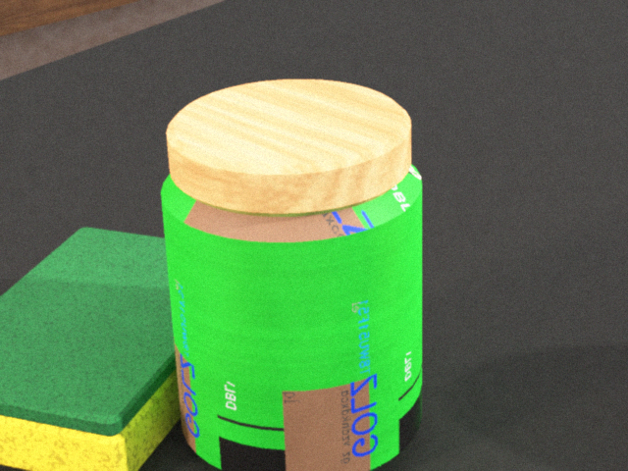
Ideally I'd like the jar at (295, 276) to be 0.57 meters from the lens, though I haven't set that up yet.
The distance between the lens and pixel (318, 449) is 0.4 meters.
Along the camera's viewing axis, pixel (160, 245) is 0.502 meters out.
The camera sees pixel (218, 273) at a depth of 0.381 meters.
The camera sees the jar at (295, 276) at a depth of 0.375 meters.
